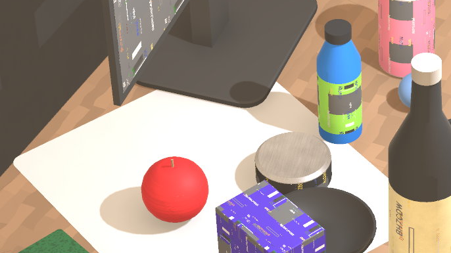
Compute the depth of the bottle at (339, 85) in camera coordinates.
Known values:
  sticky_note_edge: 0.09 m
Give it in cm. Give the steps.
Physical size ≈ 4.9 cm
Edge pixels: (317, 82), (361, 81)
Size in the image = √((361 - 317)² + (82 - 81)²) = 44 px
Focal length ≈ 2250 px
Depth = focal length × physical size / size in the image = 2250 × 4.9 / 44 = 250.6 cm
